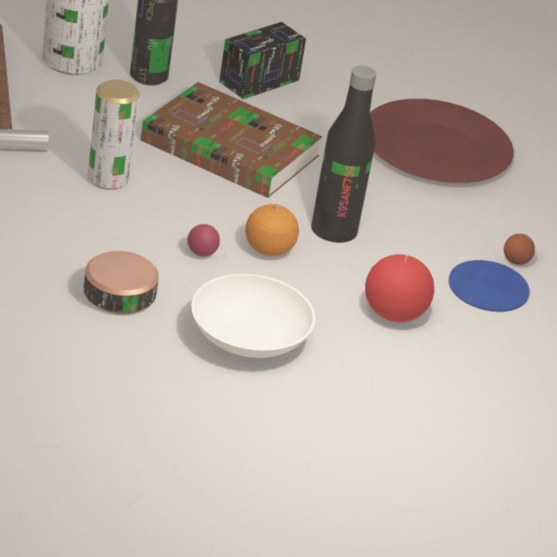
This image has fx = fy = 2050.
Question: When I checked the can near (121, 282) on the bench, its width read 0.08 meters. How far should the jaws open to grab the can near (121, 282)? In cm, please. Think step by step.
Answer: Actual size = 8.0 cm (given)
So the width is 8.0 cm.
